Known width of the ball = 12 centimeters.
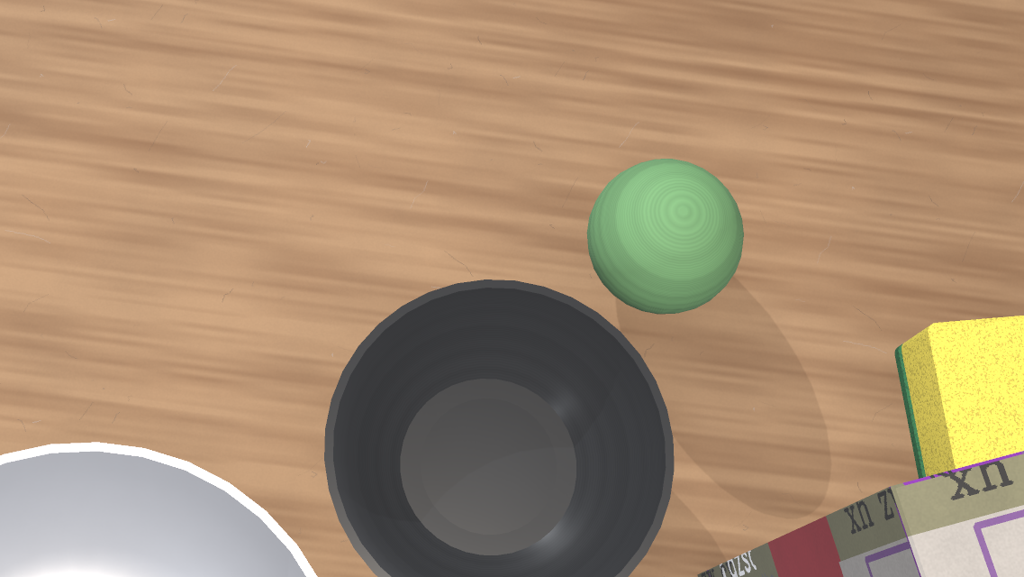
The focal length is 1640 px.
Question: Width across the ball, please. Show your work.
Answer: Physical size = 12.0 cm (as stated)
Answer: 12.0 cm
